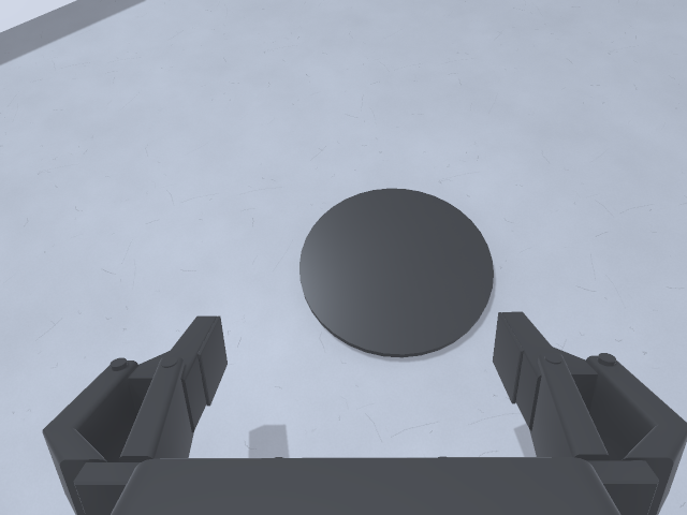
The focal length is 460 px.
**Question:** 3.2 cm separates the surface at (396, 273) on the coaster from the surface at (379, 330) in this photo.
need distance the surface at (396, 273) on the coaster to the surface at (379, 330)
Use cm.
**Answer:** 3.2 cm

